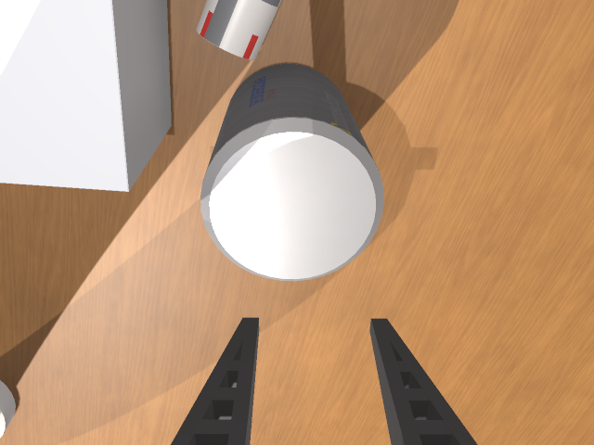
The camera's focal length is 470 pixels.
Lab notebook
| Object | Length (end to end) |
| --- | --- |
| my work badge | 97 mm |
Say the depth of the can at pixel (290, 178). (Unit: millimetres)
177 mm.

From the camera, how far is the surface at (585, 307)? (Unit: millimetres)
360 mm.

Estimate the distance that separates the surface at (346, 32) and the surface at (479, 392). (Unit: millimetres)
320 mm.

